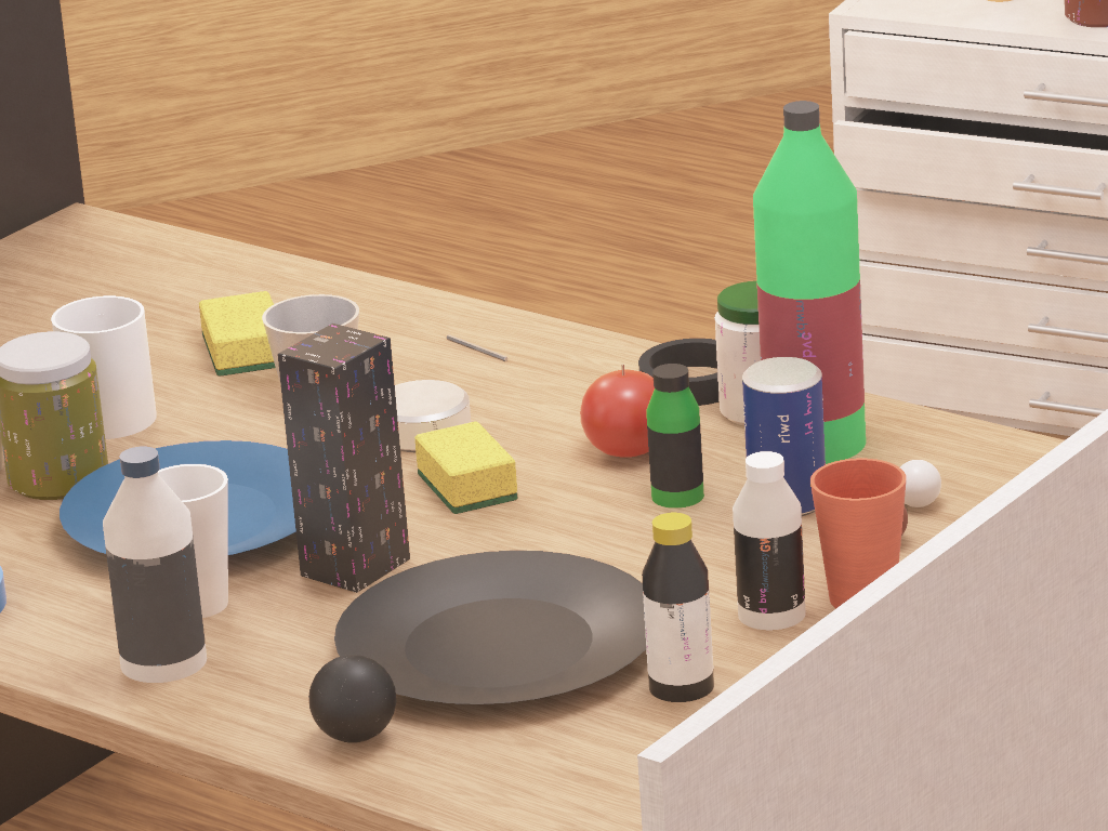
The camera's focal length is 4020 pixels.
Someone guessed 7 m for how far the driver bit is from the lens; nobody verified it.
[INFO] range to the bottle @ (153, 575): 3.13 m
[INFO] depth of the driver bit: 3.72 m
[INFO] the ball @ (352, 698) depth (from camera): 3.02 m
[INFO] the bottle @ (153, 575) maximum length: 0.19 m
